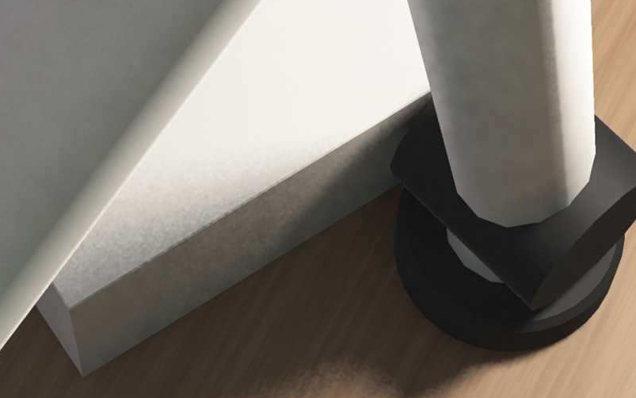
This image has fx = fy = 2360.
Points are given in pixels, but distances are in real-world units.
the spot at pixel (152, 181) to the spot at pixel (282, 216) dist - 0.075 m
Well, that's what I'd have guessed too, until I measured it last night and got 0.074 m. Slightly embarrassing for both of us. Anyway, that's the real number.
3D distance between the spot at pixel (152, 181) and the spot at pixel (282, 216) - 0.074 m
